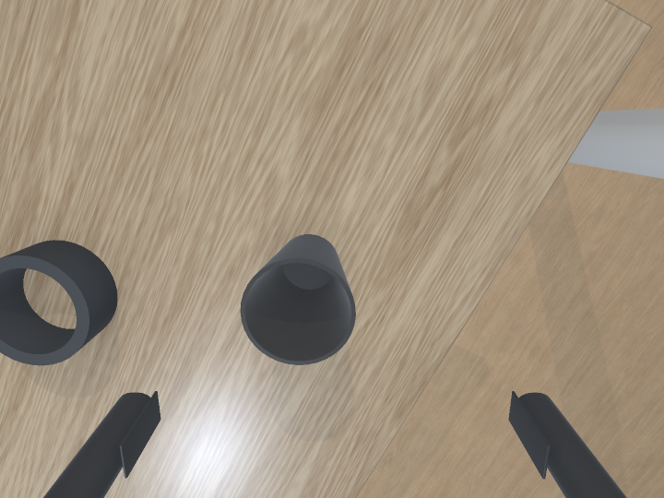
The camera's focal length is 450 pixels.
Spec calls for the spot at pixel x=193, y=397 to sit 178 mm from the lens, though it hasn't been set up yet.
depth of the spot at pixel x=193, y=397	439 mm
